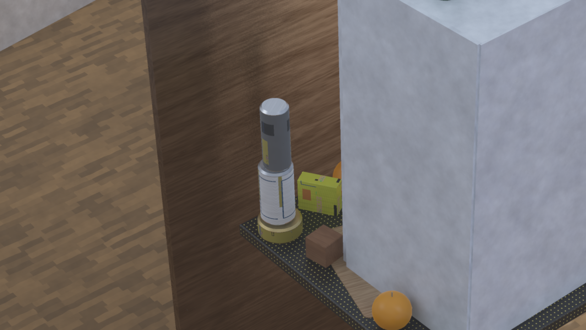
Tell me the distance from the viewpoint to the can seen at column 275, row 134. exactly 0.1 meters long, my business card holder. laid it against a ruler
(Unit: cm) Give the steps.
True size ≈ 14.0 cm
Opposite edges: (273, 98), (277, 171)
Size in pixels = √((277 − 273)² + (171 − 98)²) = 73 px
Focal length ≈ 1610 px
Depth = focal length × true size / size in pixels = 1610 × 14.0 / 73 = 308.8 cm
